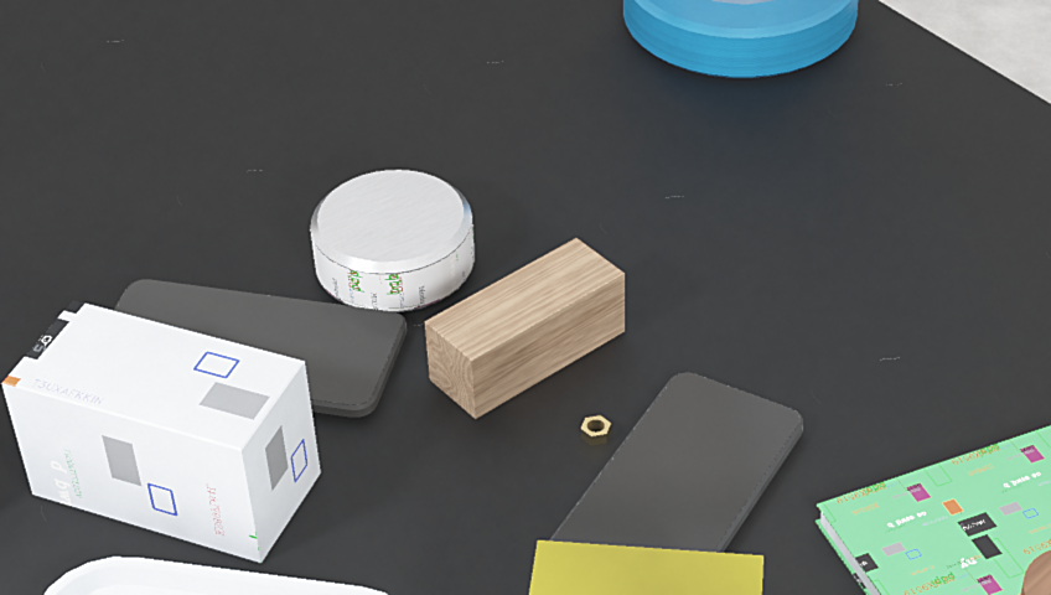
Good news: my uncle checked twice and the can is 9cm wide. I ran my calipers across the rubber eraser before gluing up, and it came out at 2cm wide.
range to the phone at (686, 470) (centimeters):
105
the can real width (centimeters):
9
